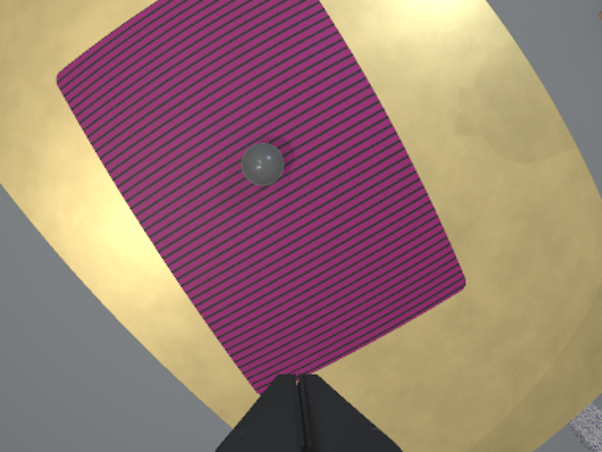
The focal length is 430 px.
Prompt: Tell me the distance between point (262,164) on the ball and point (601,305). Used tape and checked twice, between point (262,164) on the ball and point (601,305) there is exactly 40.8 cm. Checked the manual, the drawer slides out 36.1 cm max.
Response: From what you told me, 40.8 cm.

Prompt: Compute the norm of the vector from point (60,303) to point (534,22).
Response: I get 152.1 cm.

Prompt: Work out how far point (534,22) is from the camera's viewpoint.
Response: The depth is 95 cm.

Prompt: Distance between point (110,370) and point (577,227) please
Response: Straight line: 117.7 cm.

